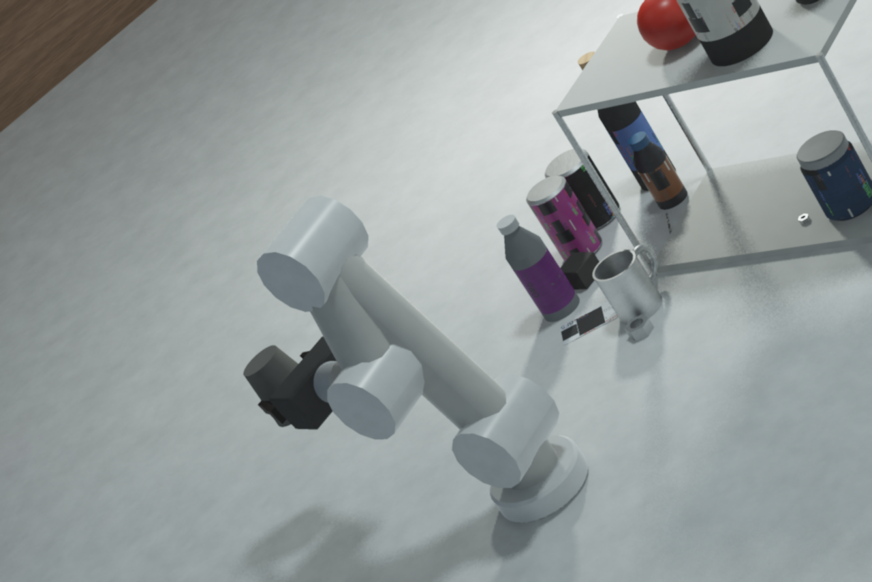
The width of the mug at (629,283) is 0.08m.
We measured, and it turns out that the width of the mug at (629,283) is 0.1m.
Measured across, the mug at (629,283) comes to 0.1m.
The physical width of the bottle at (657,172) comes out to 0.06m.
